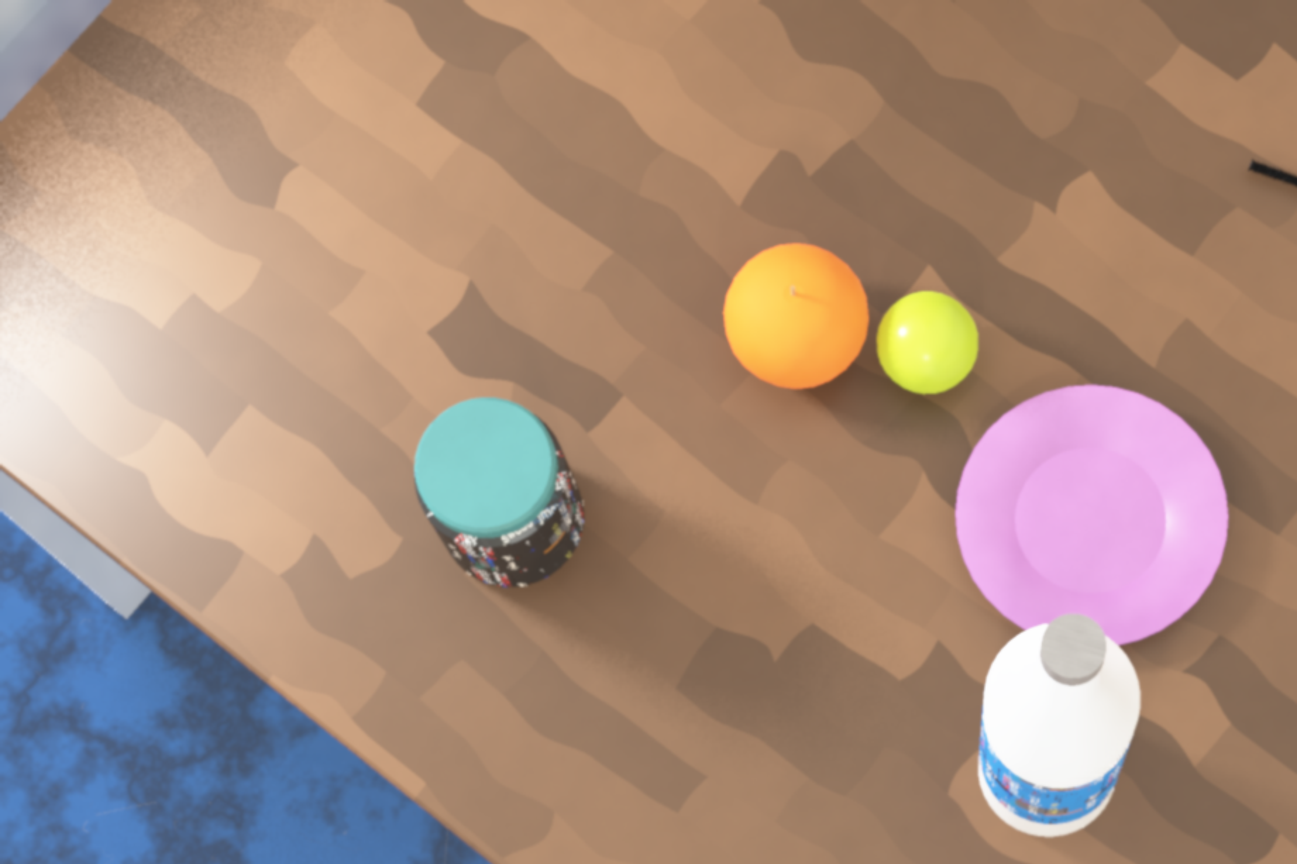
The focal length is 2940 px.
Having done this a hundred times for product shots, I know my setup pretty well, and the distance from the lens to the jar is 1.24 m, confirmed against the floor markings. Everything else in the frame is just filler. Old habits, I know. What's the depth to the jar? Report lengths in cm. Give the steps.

Depth ~ 124.0 cm (your figure)
There's nothing to calculate: the depth is 124.0 cm.
